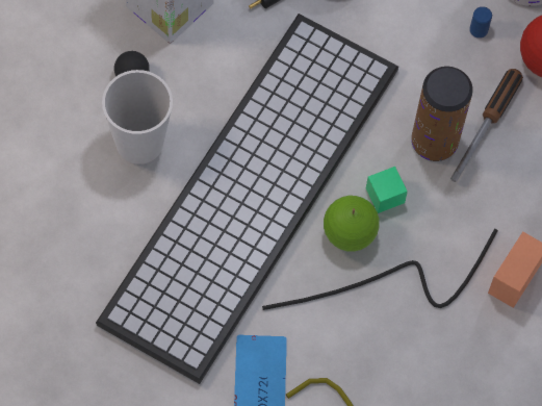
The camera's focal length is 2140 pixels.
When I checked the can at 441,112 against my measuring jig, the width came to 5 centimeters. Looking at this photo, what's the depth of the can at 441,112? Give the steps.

True size = 5.0 cm (given)
Edge pixels: (417, 107), (465, 119)
Apparent size = √((465 - 417)² + (119 - 107)²) = 49 px
Distance = focal length · true size / apparent size = 2140 · 5.0 / 49 = 218.4 cm
